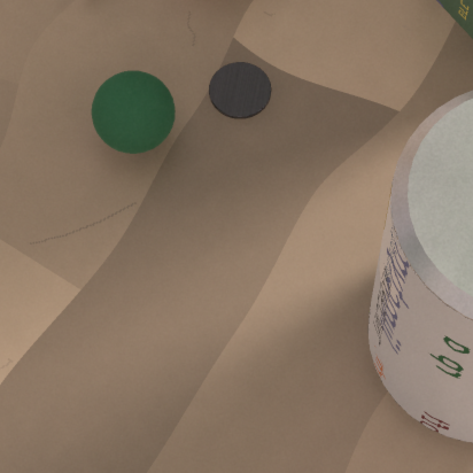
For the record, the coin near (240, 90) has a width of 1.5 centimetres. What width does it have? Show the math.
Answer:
True size = 1.5 cm (your figure)
No estimate is needed, so the answer is 1.5 cm.
